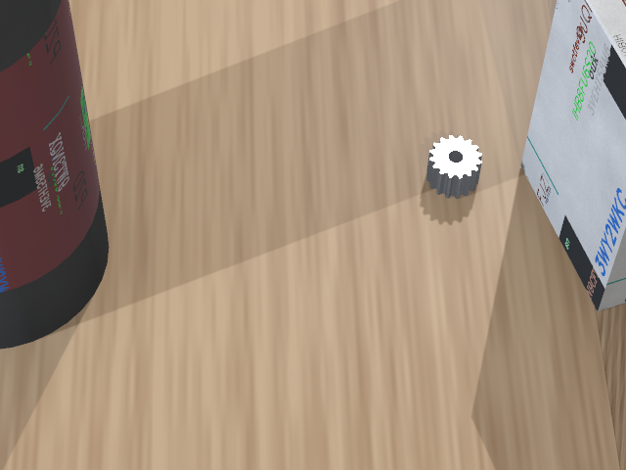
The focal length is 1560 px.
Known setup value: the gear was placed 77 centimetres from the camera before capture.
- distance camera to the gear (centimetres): 77
